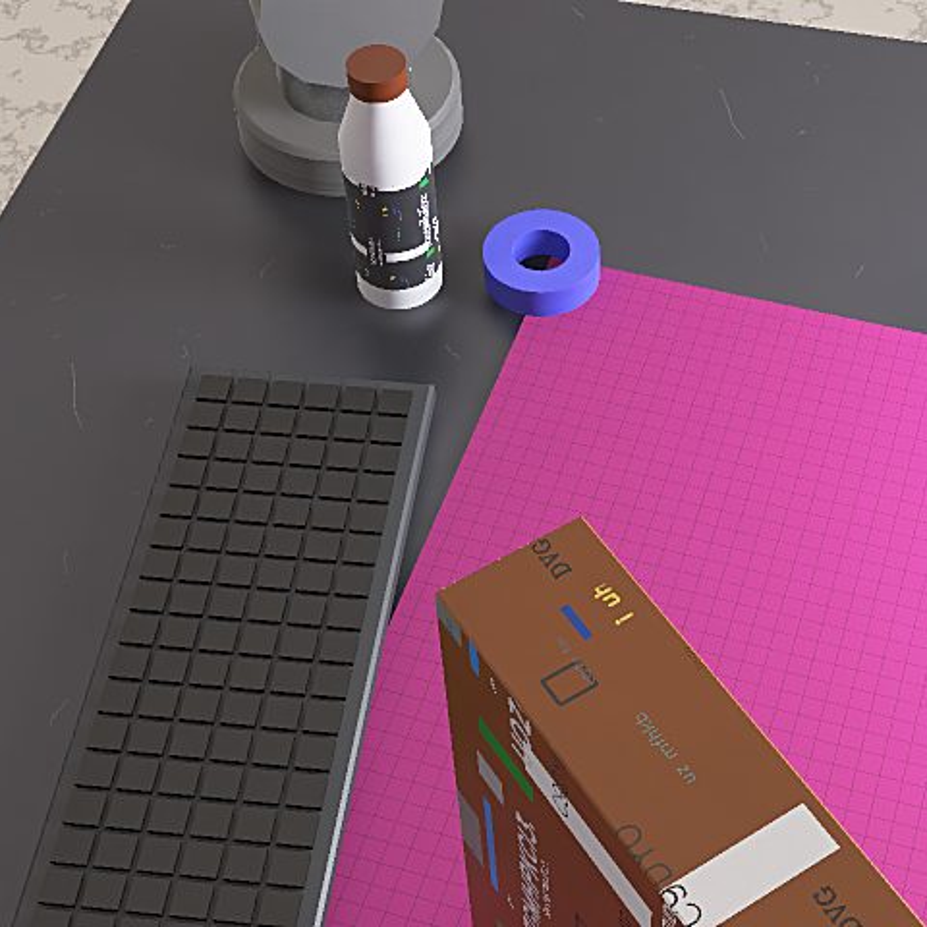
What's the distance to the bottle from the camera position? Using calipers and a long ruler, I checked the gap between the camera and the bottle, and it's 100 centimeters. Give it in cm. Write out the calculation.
Distance ≈ 100.0 cm, as given
So the depth is 100.0 cm.
